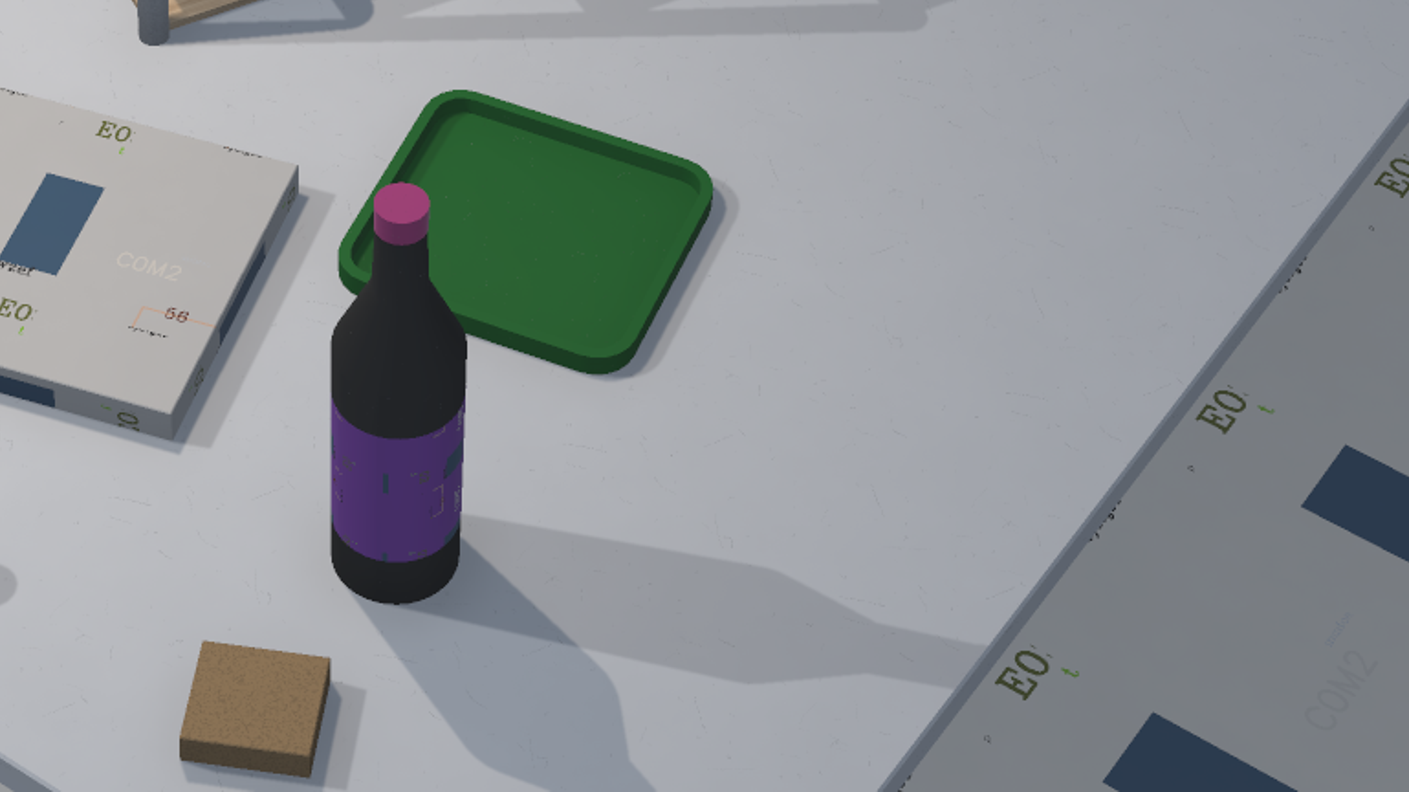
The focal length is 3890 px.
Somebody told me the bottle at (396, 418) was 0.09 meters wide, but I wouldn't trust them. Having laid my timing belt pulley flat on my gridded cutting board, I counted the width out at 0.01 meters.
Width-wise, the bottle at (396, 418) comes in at 0.07 meters.
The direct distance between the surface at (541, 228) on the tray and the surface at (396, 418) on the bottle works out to 0.35 meters.
